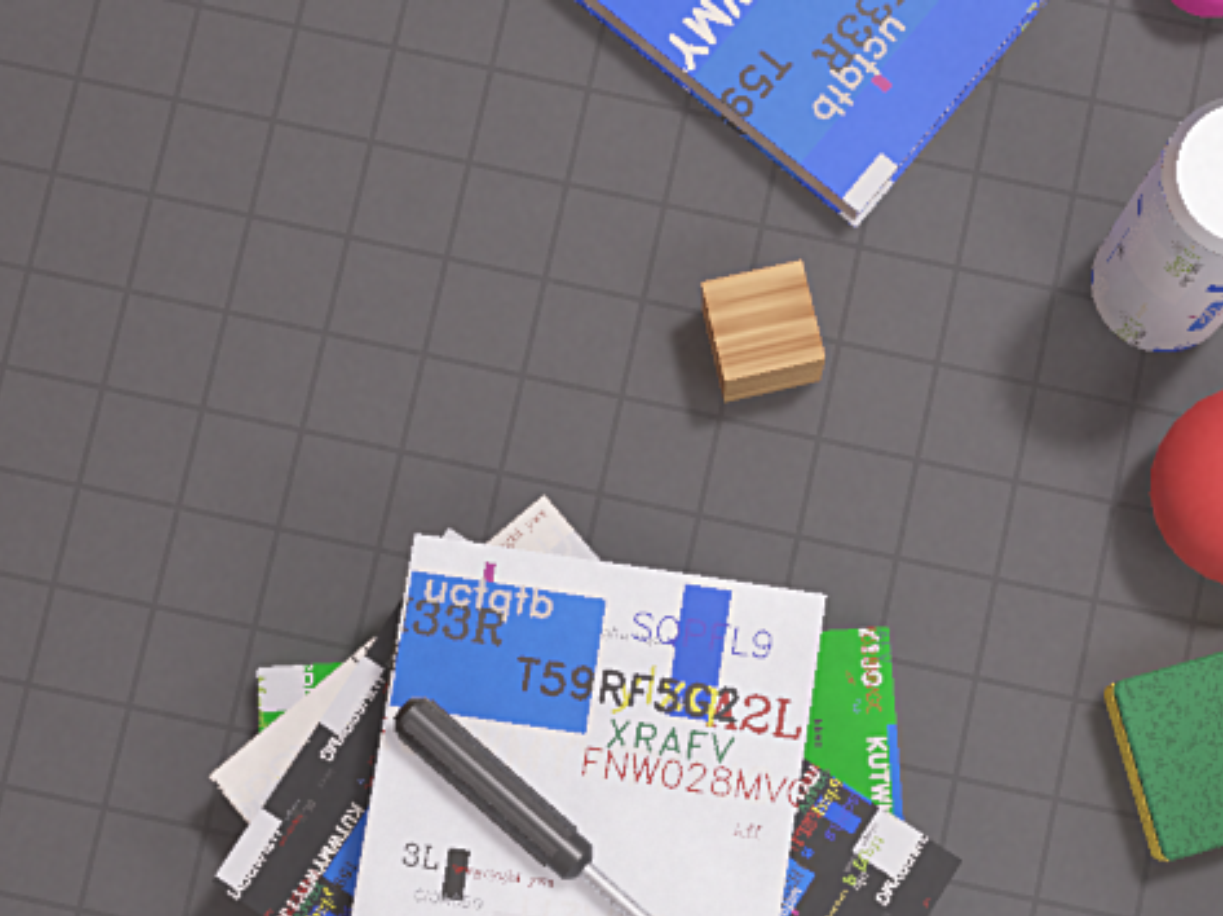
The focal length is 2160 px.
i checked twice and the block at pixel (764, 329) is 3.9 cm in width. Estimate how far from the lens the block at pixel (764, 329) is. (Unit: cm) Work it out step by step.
Actual span ≈ 3.9 cm (given)
Edge pixels: (712, 342), (815, 318)
Apparent span = √((815 - 712)² + (342 - 318)²) = 106 px
Depth = focal length × actual span / apparent span = 2160 × 3.9 / 106 = 79.5 cm
